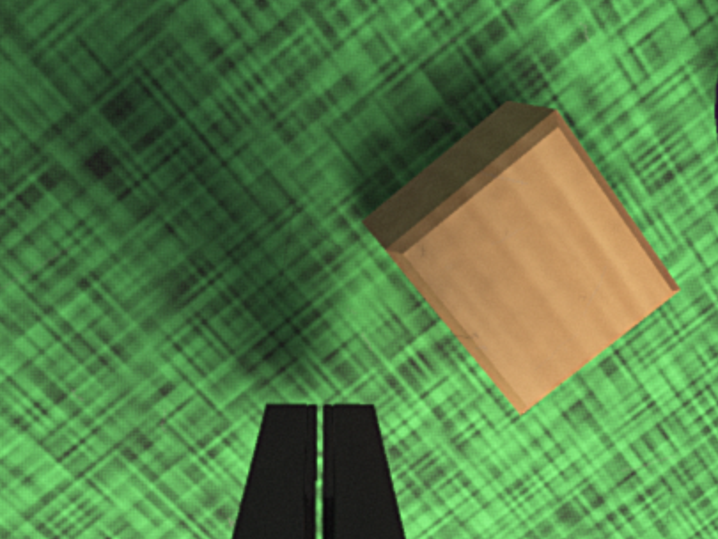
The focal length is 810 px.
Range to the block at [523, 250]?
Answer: approx. 0.107 meters
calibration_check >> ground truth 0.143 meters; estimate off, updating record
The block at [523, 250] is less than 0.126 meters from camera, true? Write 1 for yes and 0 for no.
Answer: 0
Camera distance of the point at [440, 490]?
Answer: approx. 0.186 meters
